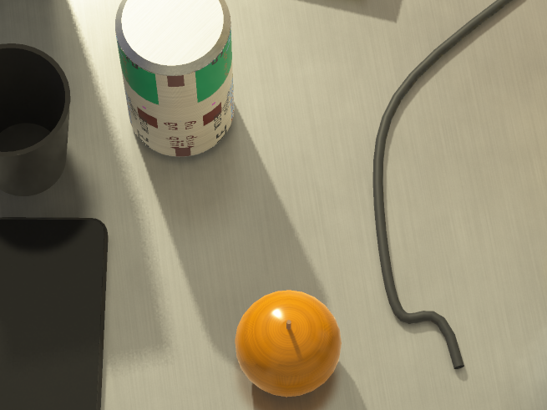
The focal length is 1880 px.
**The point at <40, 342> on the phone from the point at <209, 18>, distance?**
21.8 cm

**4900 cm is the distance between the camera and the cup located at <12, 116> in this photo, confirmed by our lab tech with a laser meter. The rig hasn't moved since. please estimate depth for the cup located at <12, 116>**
It looks closer to 116.2 cm, so I'd double-check that 4900 cm.

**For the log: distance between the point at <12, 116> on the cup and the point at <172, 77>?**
14.8 cm

